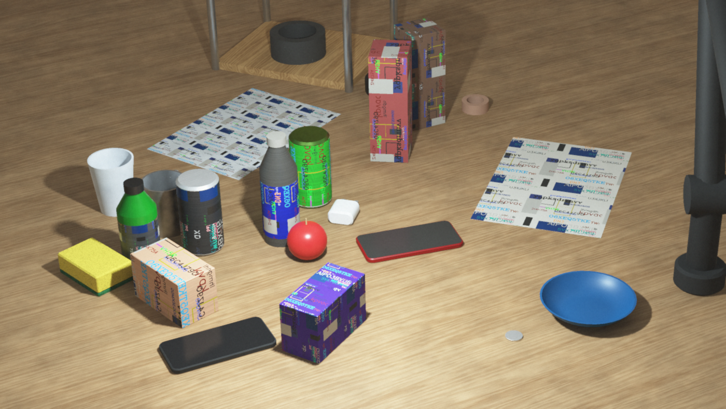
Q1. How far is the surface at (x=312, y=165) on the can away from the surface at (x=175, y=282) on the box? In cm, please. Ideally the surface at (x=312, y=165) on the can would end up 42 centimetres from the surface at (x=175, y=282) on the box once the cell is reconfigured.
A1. The vector from the surface at (x=312, y=165) on the can to the surface at (x=175, y=282) on the box has a length of 37 centimetres.

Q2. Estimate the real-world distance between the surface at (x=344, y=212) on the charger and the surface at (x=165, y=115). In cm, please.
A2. The straight-line distance between the surface at (x=344, y=212) on the charger and the surface at (x=165, y=115) is 53 centimetres.

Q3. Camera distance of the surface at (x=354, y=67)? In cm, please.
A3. The distance from the camera to the surface at (x=354, y=67) is 273 centimetres.

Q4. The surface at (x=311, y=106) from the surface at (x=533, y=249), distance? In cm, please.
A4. The surface at (x=311, y=106) and the surface at (x=533, y=249) are 63 centimetres apart.

